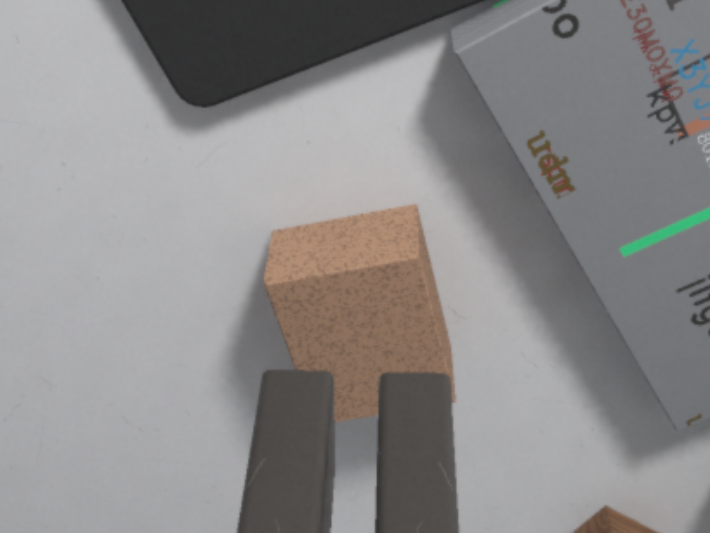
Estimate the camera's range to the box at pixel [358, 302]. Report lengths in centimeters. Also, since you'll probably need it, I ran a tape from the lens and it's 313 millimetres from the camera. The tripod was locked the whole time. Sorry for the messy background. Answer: 31.3
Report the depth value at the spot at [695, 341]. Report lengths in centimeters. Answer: 33.6
